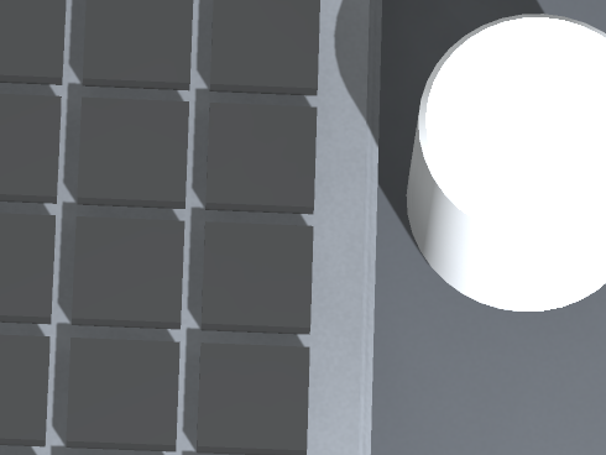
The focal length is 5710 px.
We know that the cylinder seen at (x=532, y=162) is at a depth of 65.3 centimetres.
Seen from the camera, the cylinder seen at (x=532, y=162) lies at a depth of 65.3 centimetres.
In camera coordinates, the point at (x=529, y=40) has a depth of 65.8 centimetres.
